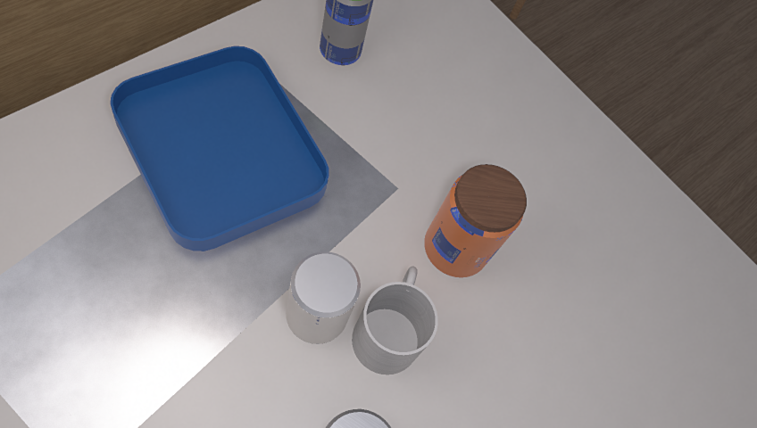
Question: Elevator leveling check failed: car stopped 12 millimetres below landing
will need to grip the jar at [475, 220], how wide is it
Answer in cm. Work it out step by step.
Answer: Distance from the camera ~ 75.3 cm
Edges: (446, 197), (502, 244)
Span in pixels = sqrt((502 - 446)**2 + (244 - 197)**2) = 73 px
Focal length ~ 670 px
Actual span = distance from the camera * span in pixels / focal length = 75.3 * 73 / 670 = 8.2 cm
